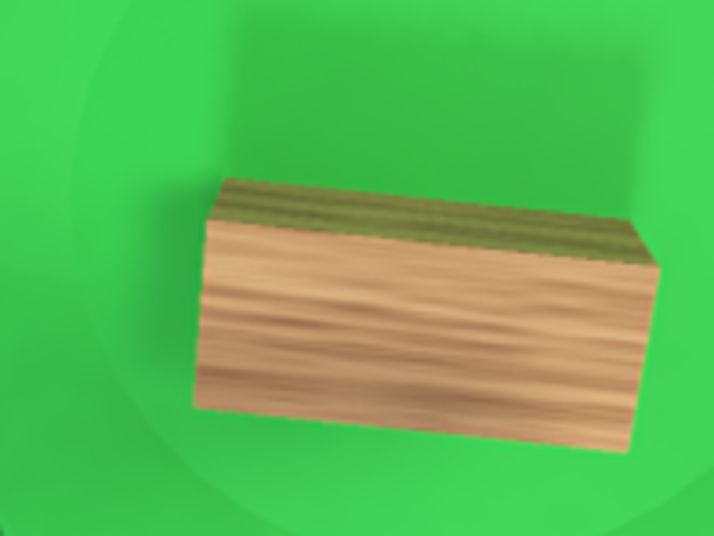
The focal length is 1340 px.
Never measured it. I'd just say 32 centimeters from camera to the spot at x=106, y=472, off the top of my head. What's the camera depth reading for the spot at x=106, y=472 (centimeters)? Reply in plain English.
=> Approximately 24.9 centimeters.
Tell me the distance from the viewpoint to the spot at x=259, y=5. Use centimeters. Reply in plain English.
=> About 22.4 centimeters.
